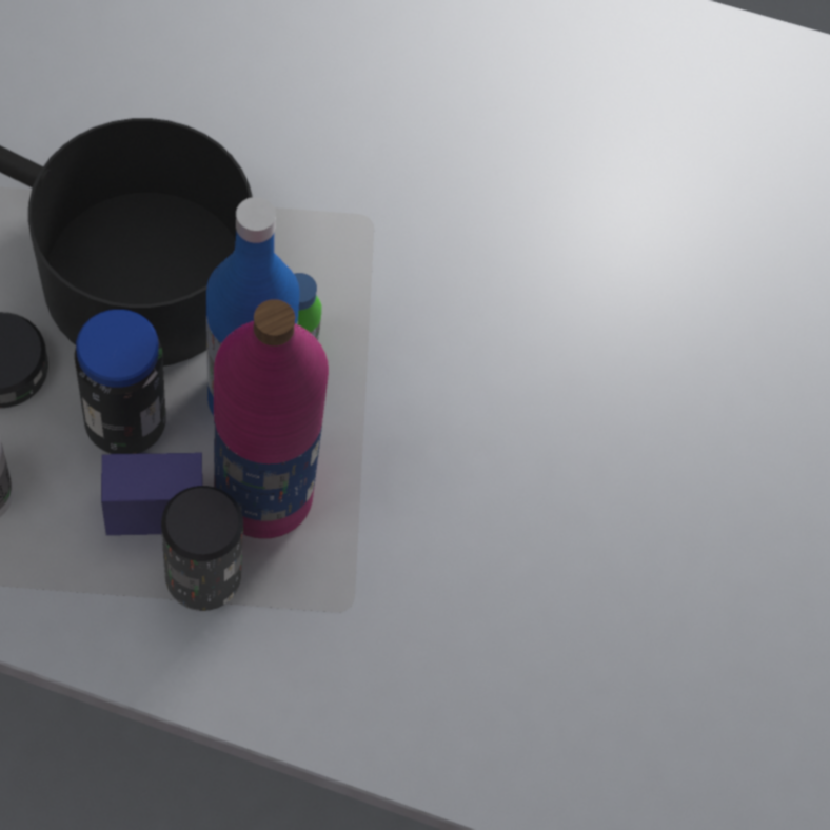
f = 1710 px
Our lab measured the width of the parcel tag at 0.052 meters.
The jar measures 0.07 meters across.
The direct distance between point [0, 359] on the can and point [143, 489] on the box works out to 0.2 meters.
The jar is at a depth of 1.41 meters.
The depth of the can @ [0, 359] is 1.53 meters.
